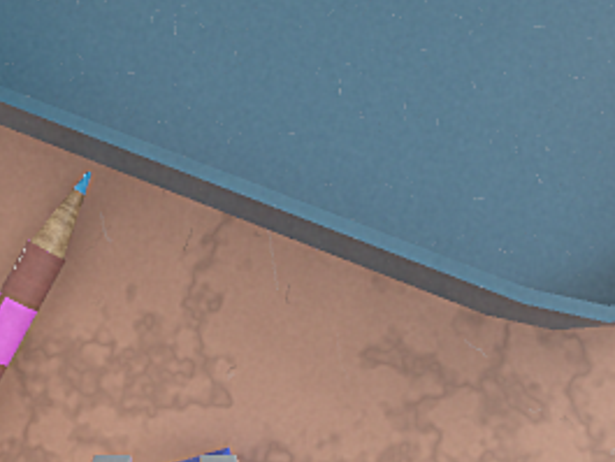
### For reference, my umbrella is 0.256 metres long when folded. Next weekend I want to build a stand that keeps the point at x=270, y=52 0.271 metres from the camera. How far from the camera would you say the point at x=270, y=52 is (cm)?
20.5 cm.

